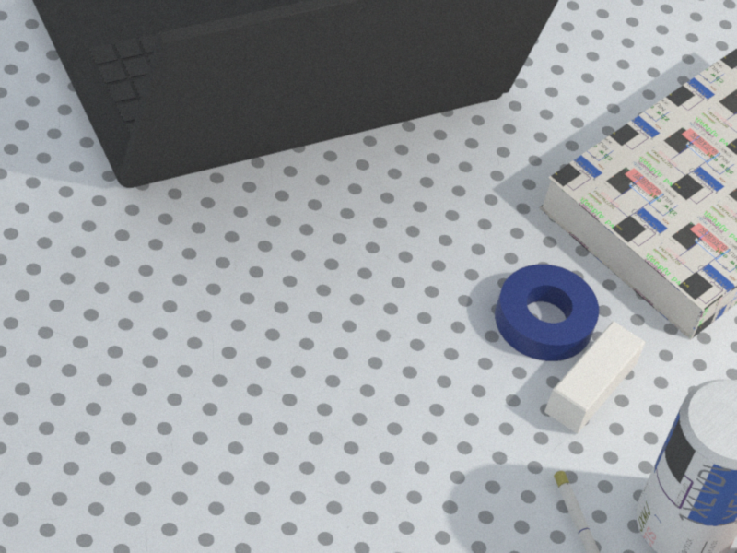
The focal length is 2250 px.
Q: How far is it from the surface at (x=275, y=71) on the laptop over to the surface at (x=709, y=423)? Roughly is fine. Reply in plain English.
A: The Euclidean distance from the surface at (x=275, y=71) on the laptop to the surface at (x=709, y=423) measures 0.4 m.
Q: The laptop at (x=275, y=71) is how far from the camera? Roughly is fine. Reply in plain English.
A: The distance between the lens and the laptop at (x=275, y=71) is 1.5 m.
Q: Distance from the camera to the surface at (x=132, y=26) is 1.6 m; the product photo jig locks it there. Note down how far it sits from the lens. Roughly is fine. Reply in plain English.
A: Relative to the camera, the surface at (x=132, y=26) sits at a depth of 1.6 m.
